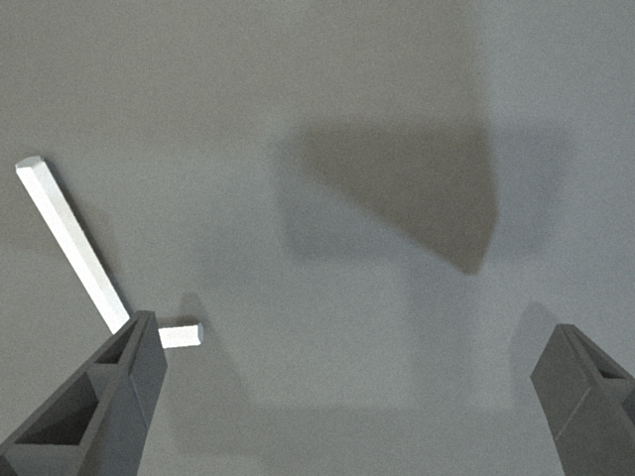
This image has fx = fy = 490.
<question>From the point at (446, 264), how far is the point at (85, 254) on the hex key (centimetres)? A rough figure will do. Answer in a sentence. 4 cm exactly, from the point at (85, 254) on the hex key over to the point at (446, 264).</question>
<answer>I get 4 cm.</answer>
